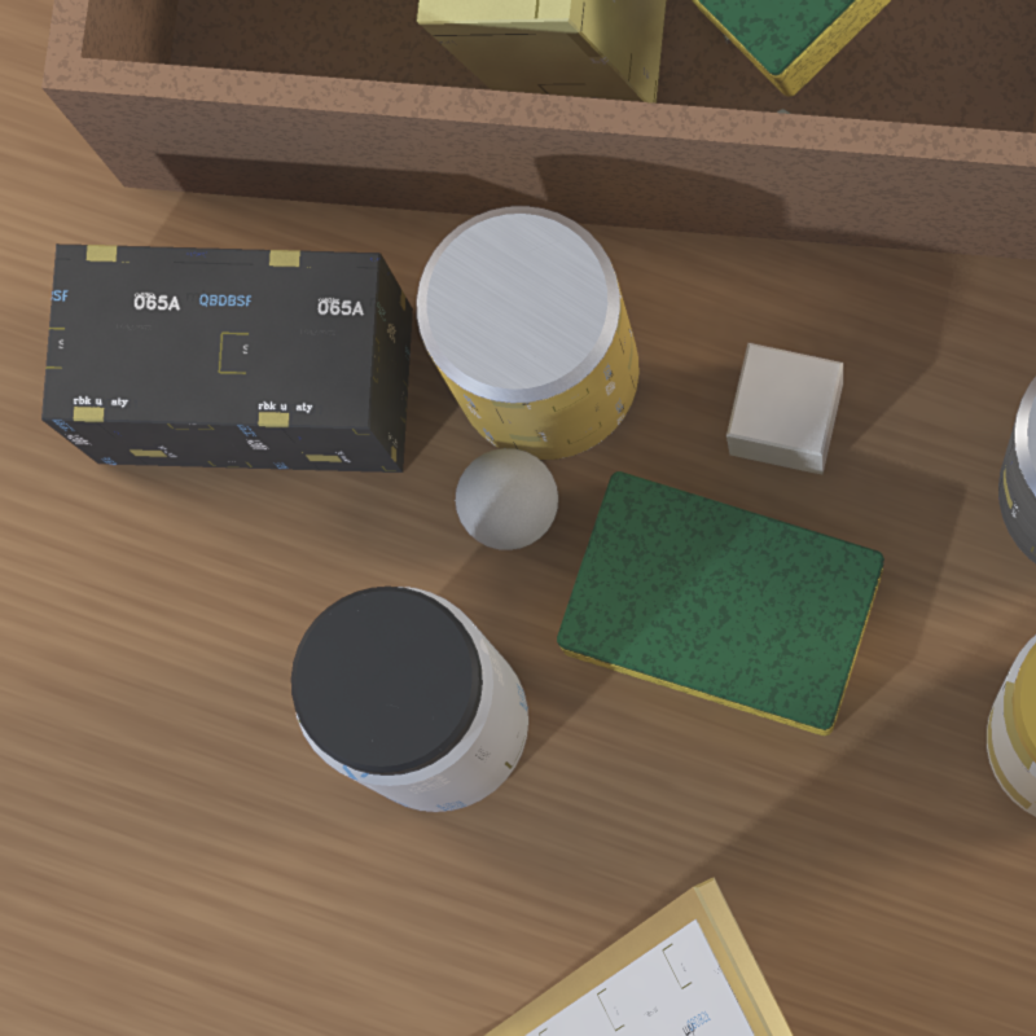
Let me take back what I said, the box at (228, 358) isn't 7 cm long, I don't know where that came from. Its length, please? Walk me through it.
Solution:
Distance ≈ 105.6 cm
Endpoints: (47, 353), (408, 363)
Size in pixels = √((408 − 47)² + (363 − 353)²) = 361 px
Focal length ≈ 2760 px
Physical size = distance × size in pixels / focal length = 105.6 × 361 / 2760 = 13.8 cm
